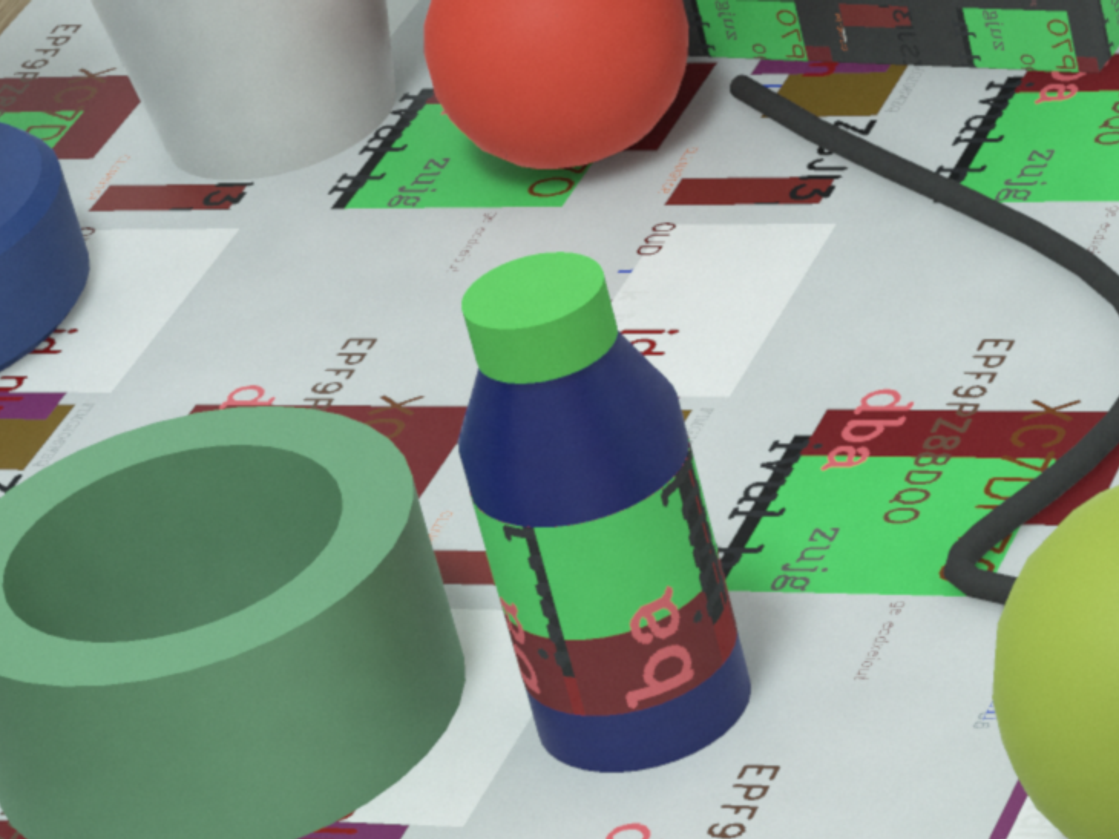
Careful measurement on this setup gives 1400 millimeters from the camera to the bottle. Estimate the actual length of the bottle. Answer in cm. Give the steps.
Distance from the camera = 140.0 cm, as given
Endpoints: (524, 256), (657, 765)
Apparent size = sqrt((657 - 524)^2 + (765 - 256)^2) = 526 px
Focal length ≈ 5160 px
Physical size = distance from the camera * apparent size / focal length = 140.0 * 526 / 5160 = 14.3 cm
